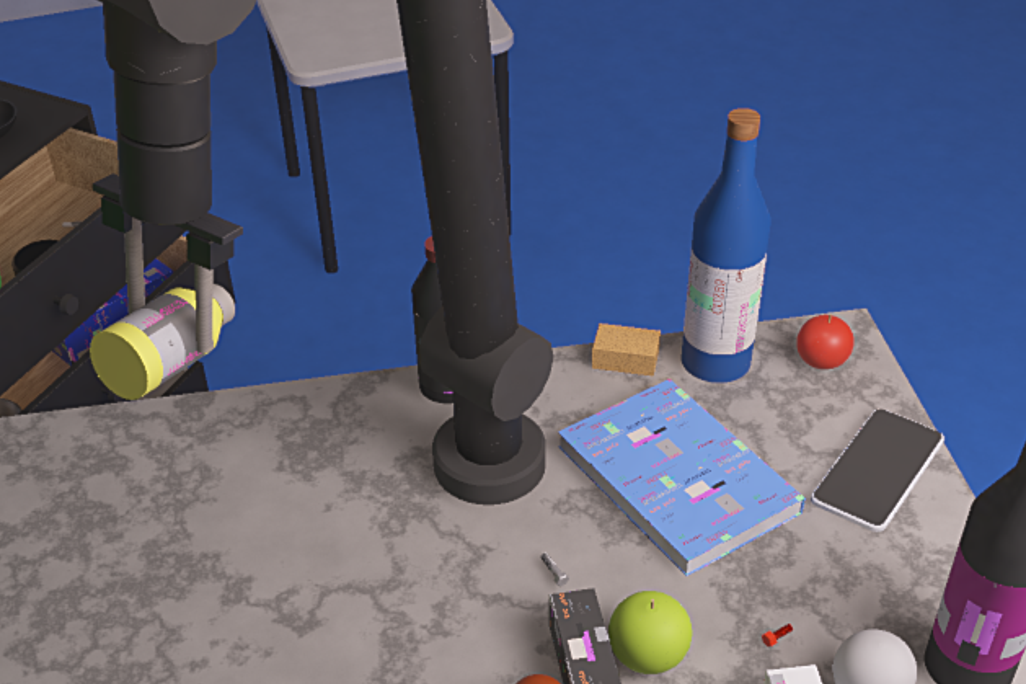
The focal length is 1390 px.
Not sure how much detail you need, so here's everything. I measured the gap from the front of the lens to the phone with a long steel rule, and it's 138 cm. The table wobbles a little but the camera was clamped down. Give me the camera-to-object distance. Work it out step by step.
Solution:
Depth = 138.0 cm (your figure)
Answer: 138.0 cm
